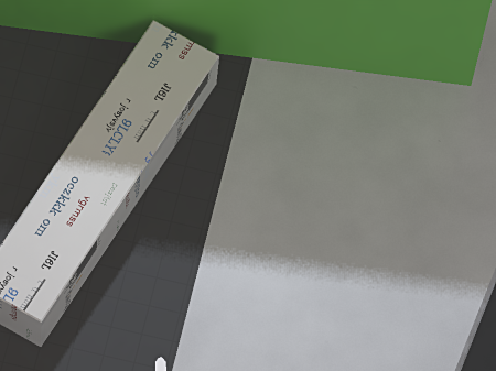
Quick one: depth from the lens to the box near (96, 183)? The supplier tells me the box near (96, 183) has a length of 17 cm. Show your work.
Physical size = 17.0 cm (your figure)
Edge pixels: (1, 324), (190, 41)
Size in the image = sqrt((190 - 1)**2 + (324 - 41)**2) = 340 px
Focal length ~ 3950 px
Distance = focal length * physical size / size in the image = 3950 * 17.0 / 340 = 197.5 cm
